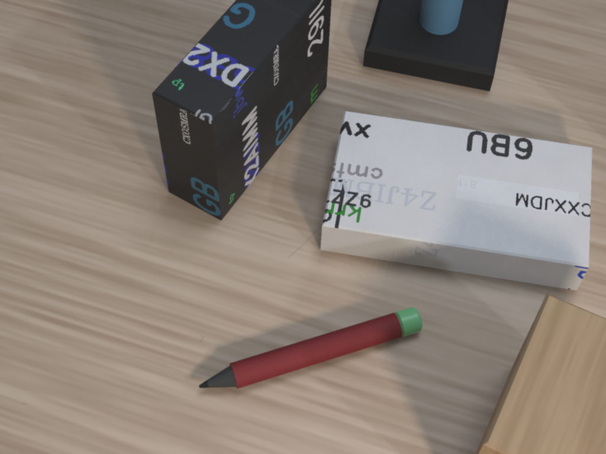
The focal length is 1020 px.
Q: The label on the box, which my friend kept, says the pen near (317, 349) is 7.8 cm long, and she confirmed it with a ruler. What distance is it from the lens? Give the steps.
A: Physical span = 7.8 cm (your figure)
Edges: (199, 386), (420, 317)
Span in the image = √((420 - 199)² + (386 - 317)²) = 232 px
Distance from the camera = focal length · physical span / span in the image = 1020 · 7.8 / 232 = 34.3 cm
